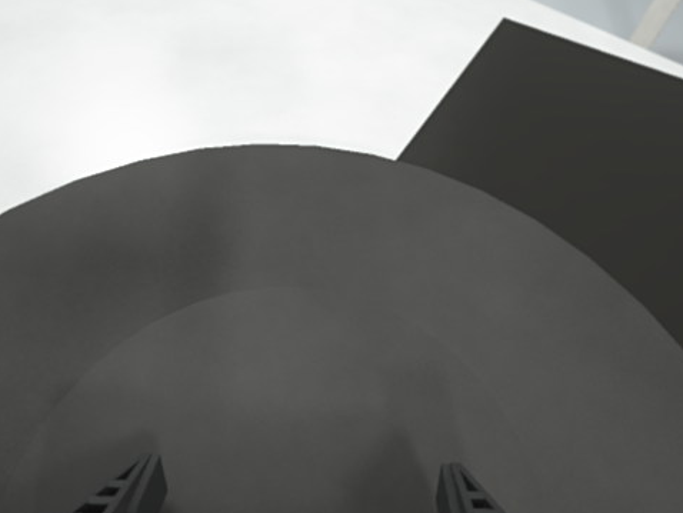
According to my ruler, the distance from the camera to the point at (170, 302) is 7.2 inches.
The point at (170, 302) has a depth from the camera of 7.2 inches.
